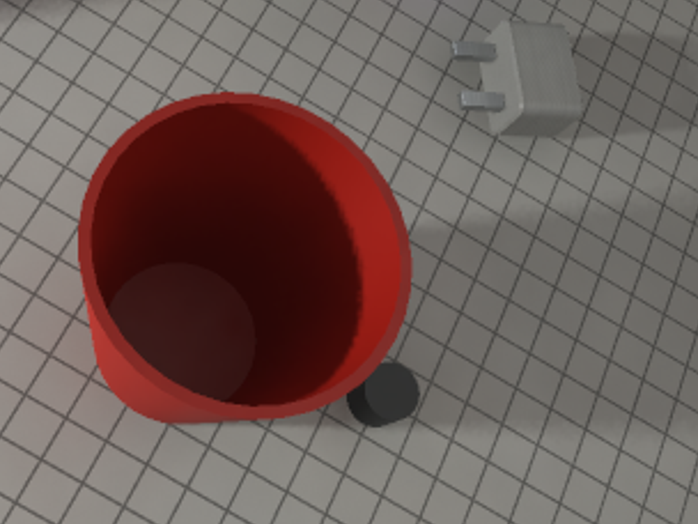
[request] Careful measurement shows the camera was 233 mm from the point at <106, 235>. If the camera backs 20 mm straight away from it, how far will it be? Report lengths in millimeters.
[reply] 253 mm.
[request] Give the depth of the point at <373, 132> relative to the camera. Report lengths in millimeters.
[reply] 349 mm.
